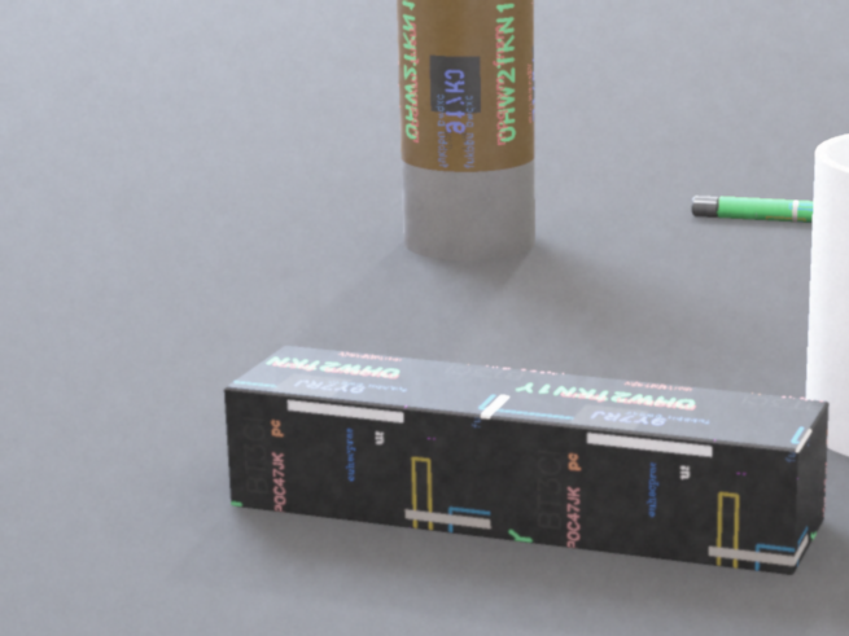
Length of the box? 19 cm
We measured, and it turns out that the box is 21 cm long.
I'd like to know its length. 21 cm
